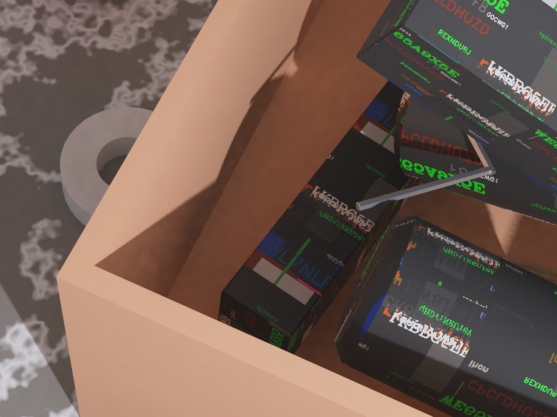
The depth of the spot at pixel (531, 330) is 0.479 metres.
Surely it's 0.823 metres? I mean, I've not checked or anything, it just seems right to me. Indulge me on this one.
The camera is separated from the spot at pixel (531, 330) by 0.479 metres.
